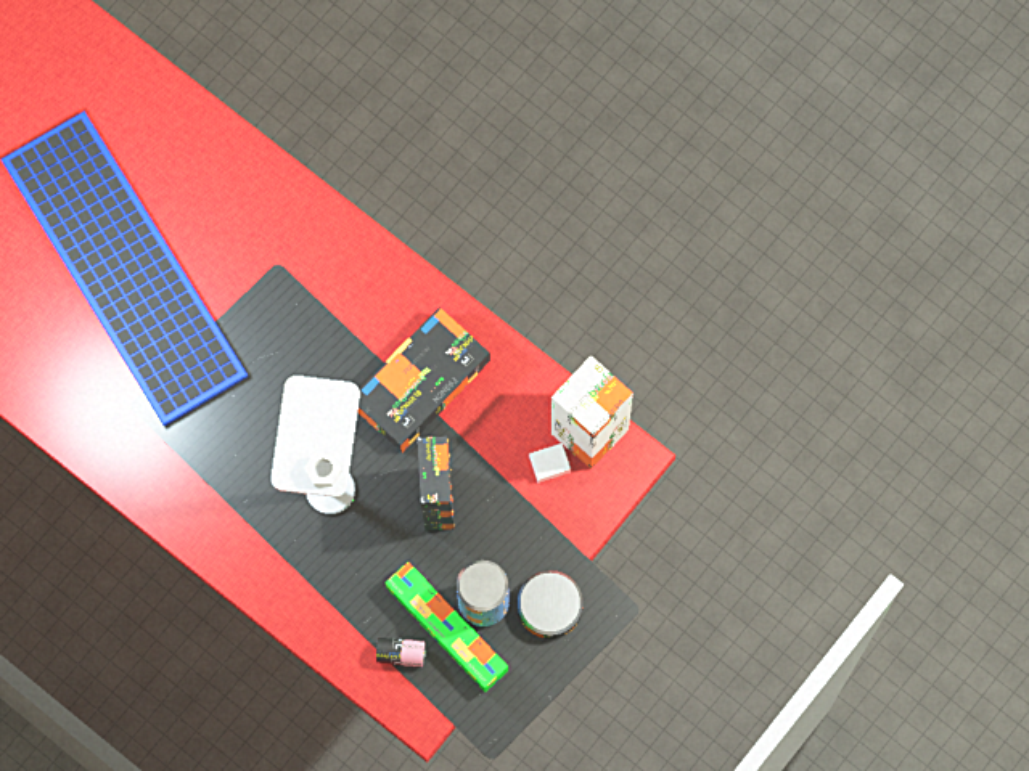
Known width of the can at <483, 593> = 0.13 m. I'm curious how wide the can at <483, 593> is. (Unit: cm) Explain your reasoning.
Physical span: about 13.0 cm (your figure)
No estimate is needed, so the answer is 13.0 cm.
